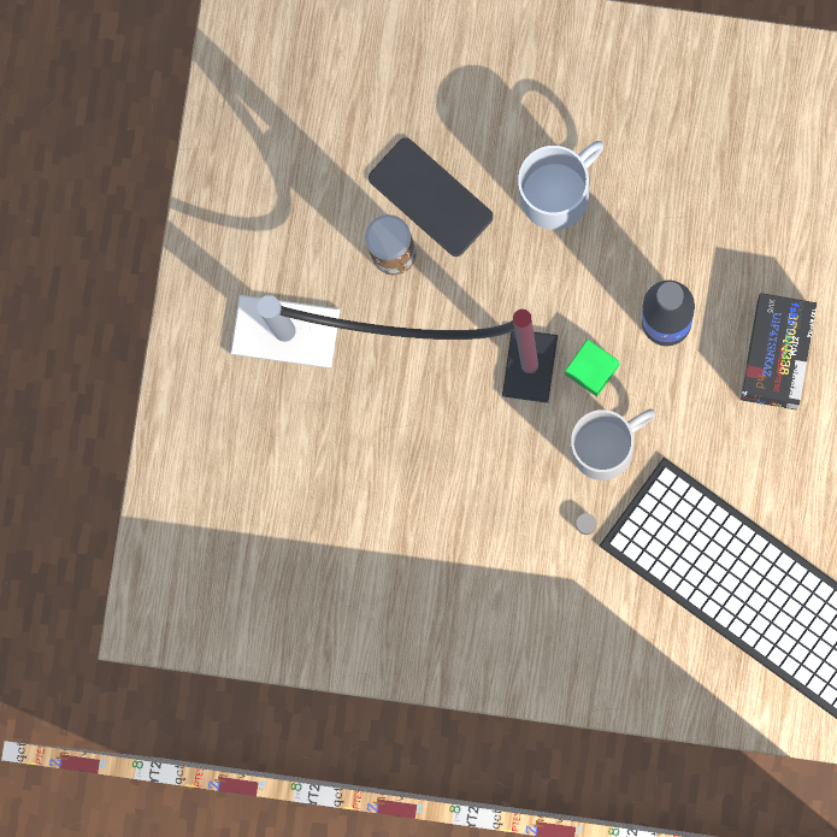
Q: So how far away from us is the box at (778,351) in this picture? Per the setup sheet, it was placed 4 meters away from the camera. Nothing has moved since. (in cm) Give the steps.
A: Distance = 400.0 cm (from the question)
There's nothing to calculate: the depth is 400.0 cm.
